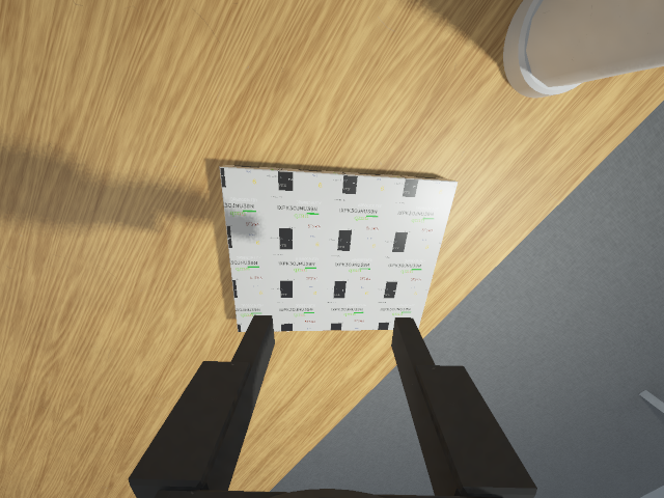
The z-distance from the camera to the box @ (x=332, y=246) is 10 inches.
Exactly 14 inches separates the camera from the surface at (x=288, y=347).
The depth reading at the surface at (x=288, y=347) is 14 inches.
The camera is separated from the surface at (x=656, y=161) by 41.3 inches.
